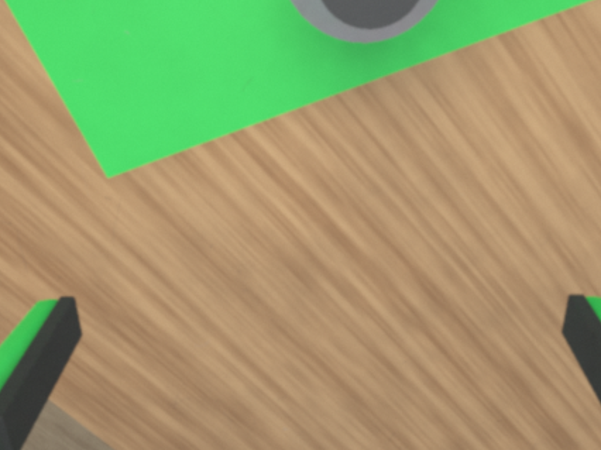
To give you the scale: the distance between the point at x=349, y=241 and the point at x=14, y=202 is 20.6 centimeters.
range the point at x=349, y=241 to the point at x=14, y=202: 20.6 centimeters
